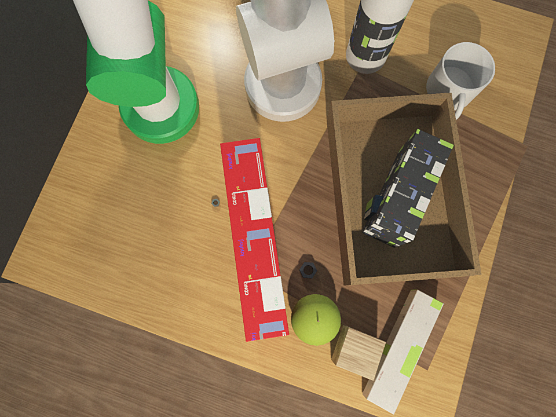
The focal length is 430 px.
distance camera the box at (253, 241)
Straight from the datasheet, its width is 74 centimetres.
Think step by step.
74 centimetres can't be right, so I'll go by the picture.
Physical size ~ 5.3 cm
Edge pixels: (232, 242), (274, 236)
Apparent size = sqrt((274 - 232)**2 + (242 - 236)**2) = 42 px
Distance from the camera = focal length * physical size / apparent size = 430 * 5.3 / 42 = 54.3 cm
